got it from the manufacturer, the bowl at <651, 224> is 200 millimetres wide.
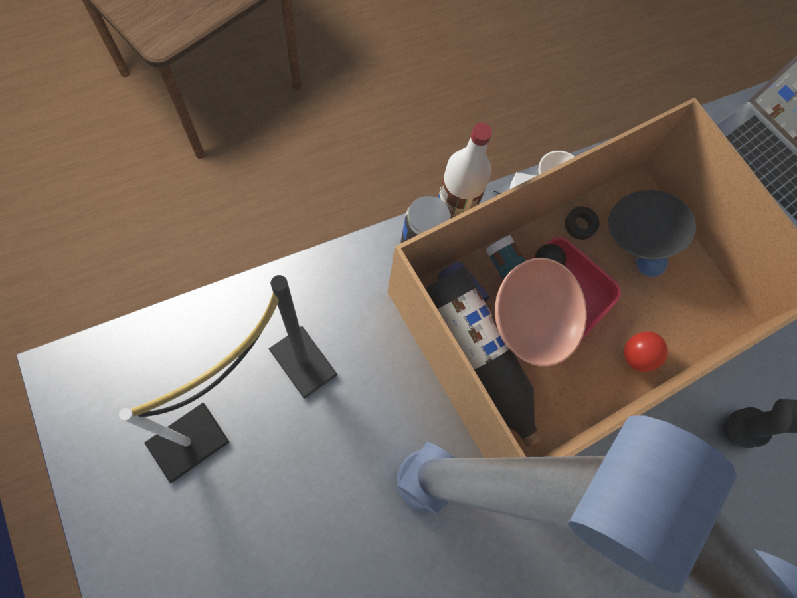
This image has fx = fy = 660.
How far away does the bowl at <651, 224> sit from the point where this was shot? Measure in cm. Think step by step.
True size = 20.0 cm (your figure)
Edge pixels: (608, 224), (695, 224)
Size in pixels = 695 - 608 = 87 px
Depth = focal length · true size / size in pixels = 660 · 20.0 / 87 = 151.7 cm
